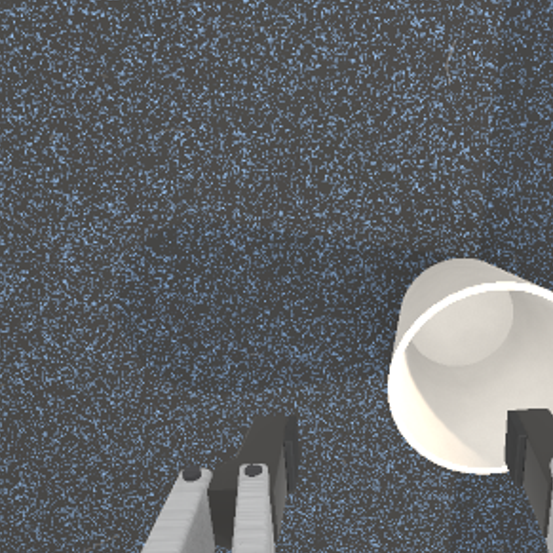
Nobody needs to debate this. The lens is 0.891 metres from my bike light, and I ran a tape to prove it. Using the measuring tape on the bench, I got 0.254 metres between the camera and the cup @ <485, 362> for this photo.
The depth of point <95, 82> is 0.24 metres.
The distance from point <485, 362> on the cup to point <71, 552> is 0.214 metres.
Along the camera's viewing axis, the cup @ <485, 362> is 0.254 metres out.
